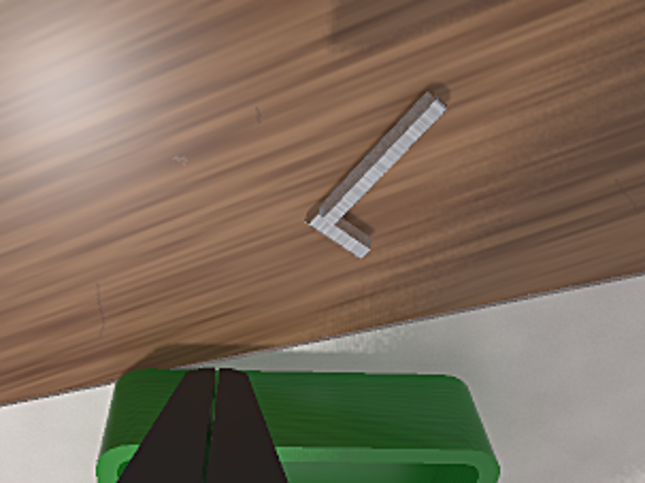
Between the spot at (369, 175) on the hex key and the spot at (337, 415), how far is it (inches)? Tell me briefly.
roughly 2.9 inches
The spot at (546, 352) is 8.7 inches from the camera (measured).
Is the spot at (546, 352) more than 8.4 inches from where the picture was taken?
yes
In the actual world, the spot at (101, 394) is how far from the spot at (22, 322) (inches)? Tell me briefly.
I get 1.5 inches.
